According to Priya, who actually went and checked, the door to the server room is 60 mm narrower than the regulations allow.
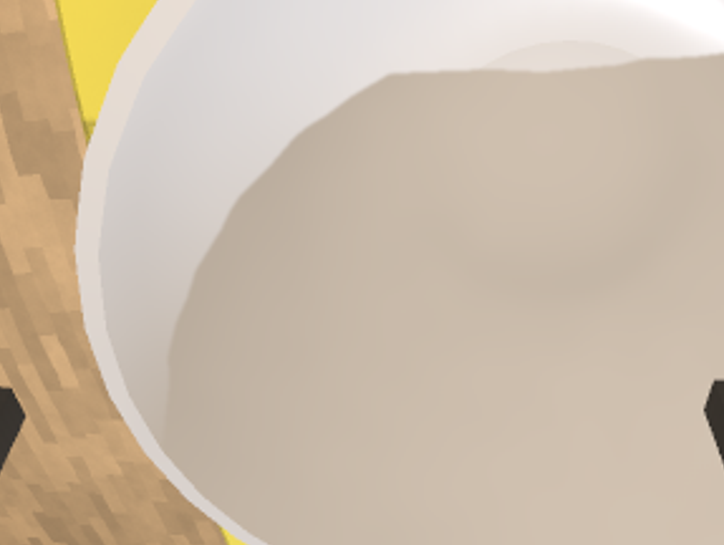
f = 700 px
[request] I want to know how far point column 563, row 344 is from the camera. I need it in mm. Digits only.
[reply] 142
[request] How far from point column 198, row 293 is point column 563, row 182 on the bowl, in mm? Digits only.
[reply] 66
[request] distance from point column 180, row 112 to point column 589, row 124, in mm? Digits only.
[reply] 70
